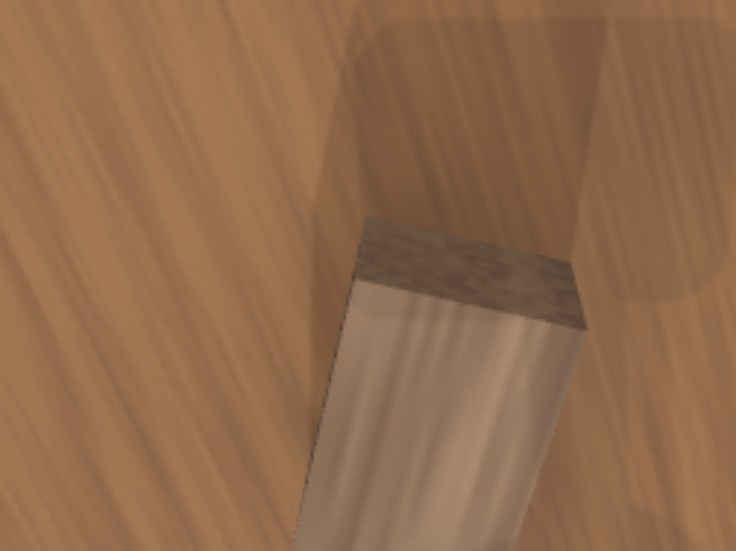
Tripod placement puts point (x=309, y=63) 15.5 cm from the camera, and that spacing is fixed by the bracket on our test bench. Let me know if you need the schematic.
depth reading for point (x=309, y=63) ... 15.5 cm
